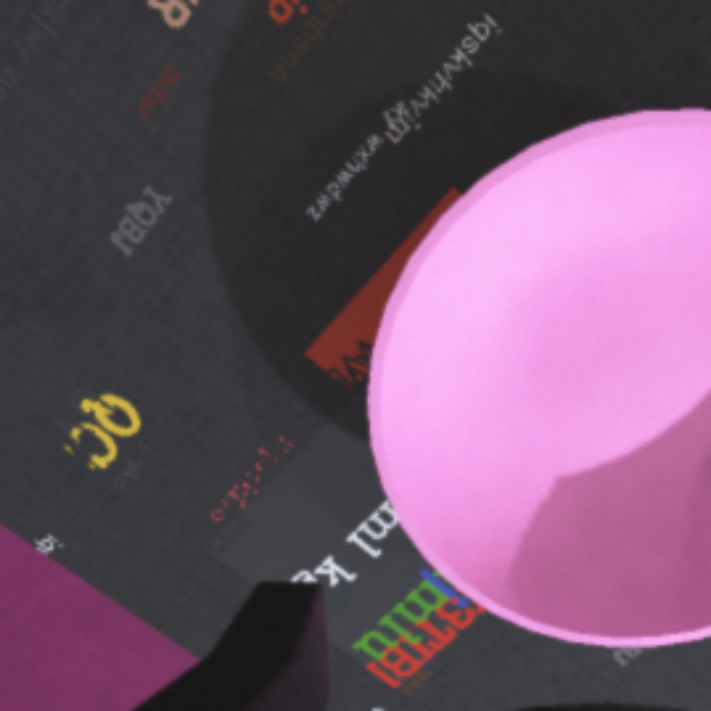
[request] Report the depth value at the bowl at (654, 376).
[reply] 9.4in.
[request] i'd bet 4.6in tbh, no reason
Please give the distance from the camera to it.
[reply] 9.4in.
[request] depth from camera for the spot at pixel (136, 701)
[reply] 52.7in.
